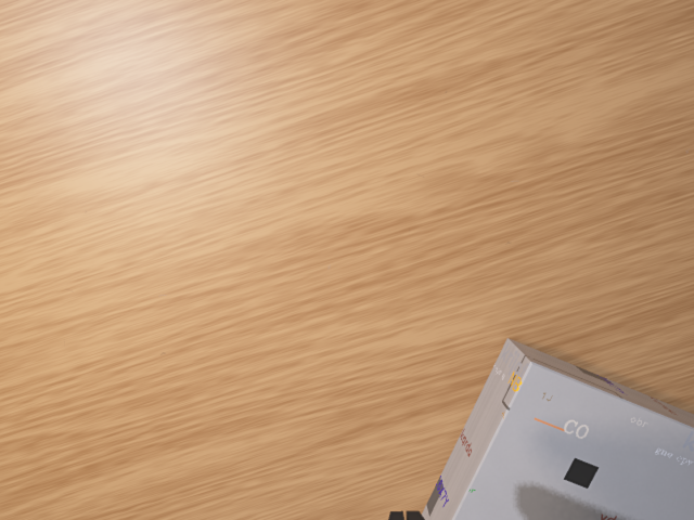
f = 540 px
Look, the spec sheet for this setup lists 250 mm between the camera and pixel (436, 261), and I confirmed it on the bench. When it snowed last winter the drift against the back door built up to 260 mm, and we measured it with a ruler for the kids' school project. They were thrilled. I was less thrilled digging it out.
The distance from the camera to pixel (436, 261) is 250 mm.
